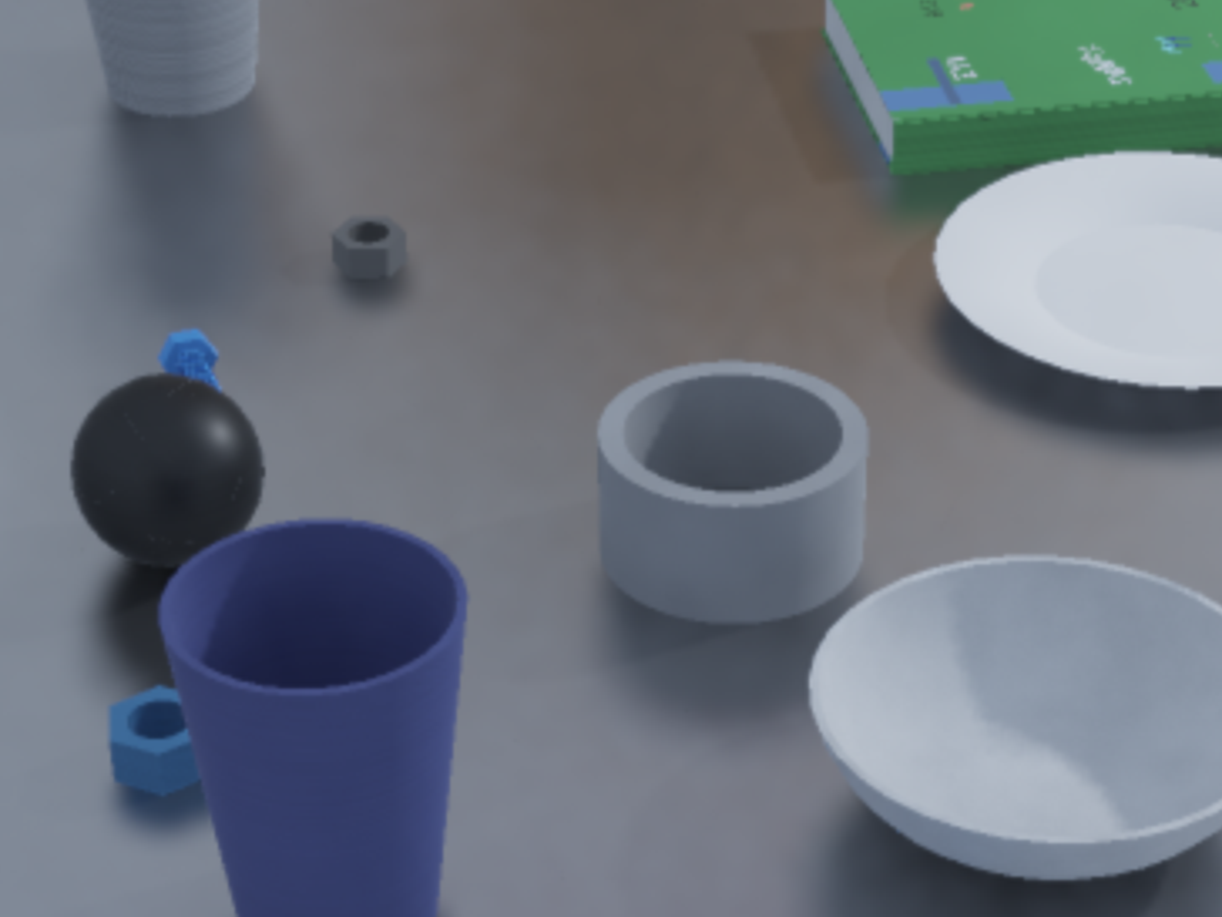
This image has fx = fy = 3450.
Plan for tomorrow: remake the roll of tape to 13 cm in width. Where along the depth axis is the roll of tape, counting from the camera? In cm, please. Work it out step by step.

Actual size ≈ 9.0 cm
Edges: (599, 493), (864, 493)
Size in the image = 864 − 599 = 265 px
Distance = focal length × actual size / size in the image = 3450 × 9.0 / 265 = 117.2 cm
